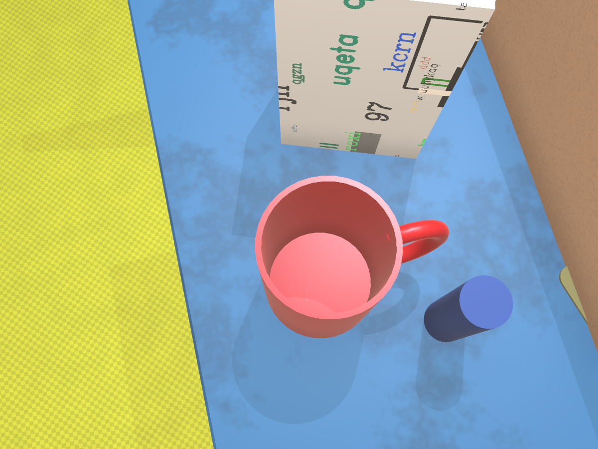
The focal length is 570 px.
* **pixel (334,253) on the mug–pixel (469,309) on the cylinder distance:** 11.2 cm
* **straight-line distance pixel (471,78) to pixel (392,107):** 11.8 cm
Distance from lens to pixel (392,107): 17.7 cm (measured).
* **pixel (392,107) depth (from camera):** 17.7 cm
